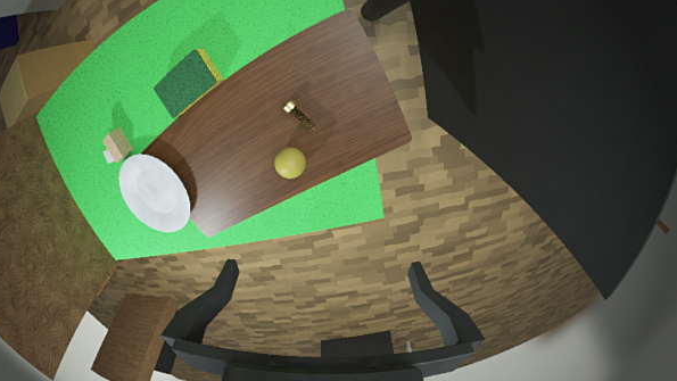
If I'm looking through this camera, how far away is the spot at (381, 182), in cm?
128.3 cm

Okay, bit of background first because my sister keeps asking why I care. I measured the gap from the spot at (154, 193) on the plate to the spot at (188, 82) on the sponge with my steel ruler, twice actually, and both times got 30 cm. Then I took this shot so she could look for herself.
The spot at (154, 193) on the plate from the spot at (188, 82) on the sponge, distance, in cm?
30 cm

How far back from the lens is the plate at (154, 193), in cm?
48.2 cm

